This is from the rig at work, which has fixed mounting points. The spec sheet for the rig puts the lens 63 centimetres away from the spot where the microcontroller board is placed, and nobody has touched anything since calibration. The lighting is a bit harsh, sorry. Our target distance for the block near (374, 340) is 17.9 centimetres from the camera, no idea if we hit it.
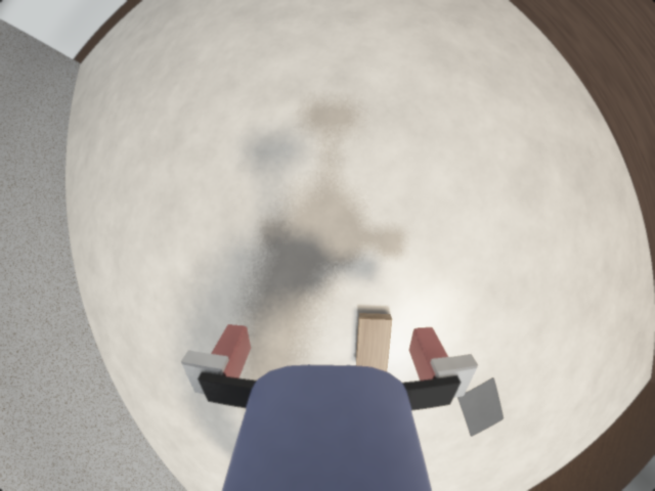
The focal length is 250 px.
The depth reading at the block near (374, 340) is 24.5 centimetres.
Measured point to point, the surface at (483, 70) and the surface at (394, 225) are 26.8 centimetres apart.
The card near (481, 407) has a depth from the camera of 24 centimetres.
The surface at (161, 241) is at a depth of 31.4 centimetres.
